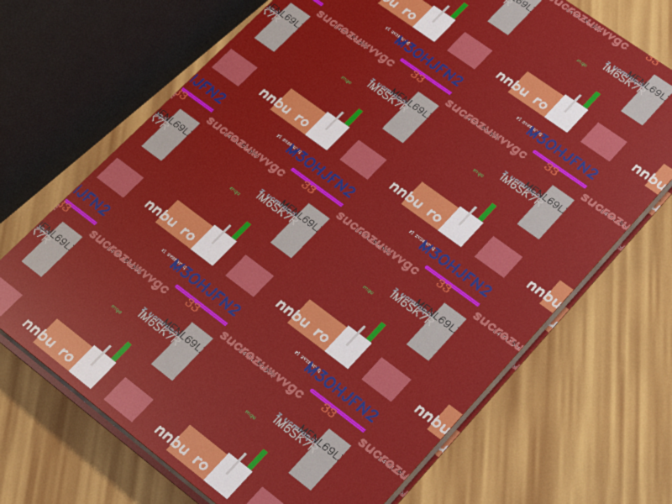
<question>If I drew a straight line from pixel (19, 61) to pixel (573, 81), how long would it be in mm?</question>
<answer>176 mm.</answer>
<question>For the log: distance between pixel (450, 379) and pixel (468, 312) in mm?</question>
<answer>22 mm.</answer>
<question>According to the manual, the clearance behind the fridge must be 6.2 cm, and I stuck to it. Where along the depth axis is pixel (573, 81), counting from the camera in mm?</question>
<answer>633 mm.</answer>
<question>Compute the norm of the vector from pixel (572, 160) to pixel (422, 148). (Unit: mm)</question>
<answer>46 mm.</answer>
